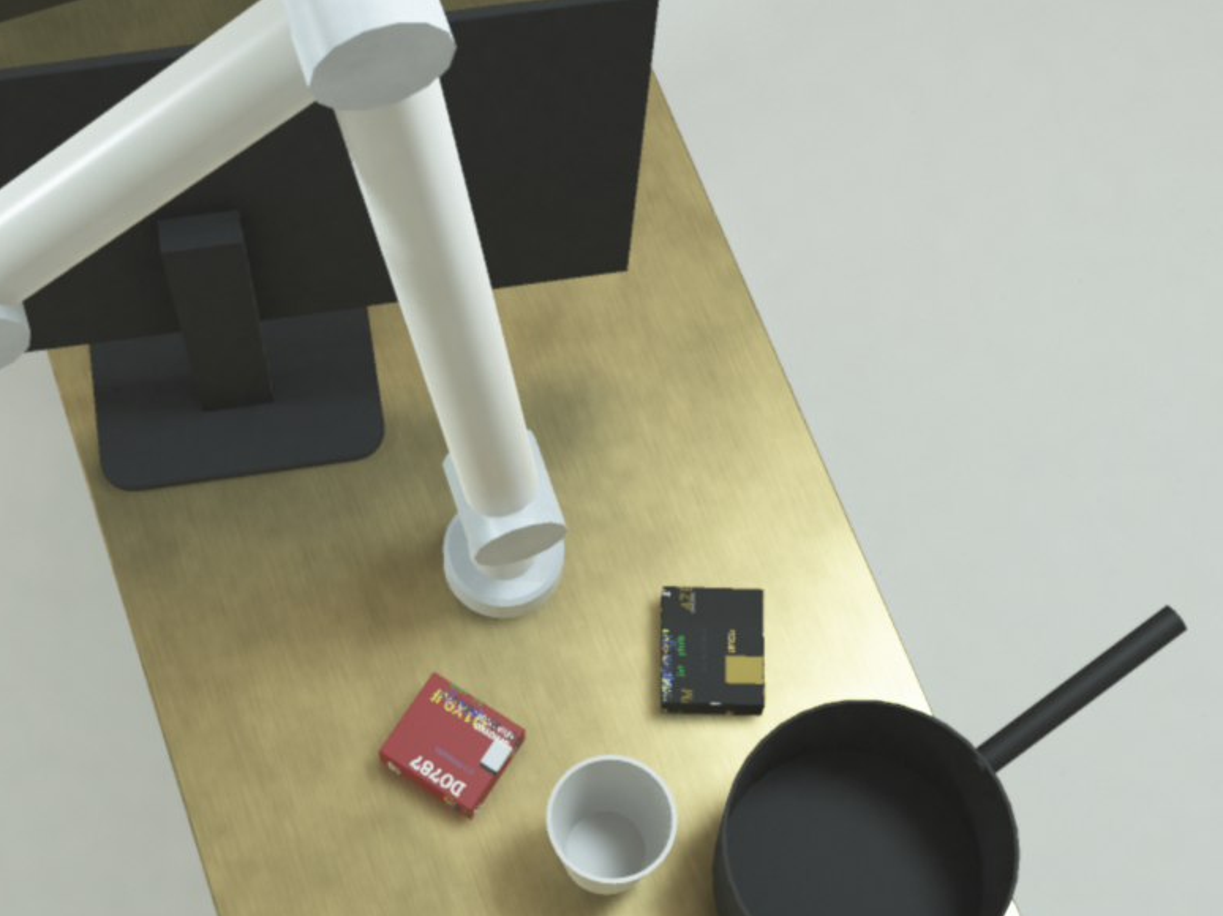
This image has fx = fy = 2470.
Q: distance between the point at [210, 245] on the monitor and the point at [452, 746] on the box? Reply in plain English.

My estimate is 0.41m.

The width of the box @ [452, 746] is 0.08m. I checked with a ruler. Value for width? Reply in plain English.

0.08m wide.

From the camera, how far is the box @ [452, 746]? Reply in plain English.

The depth is 1.75m.

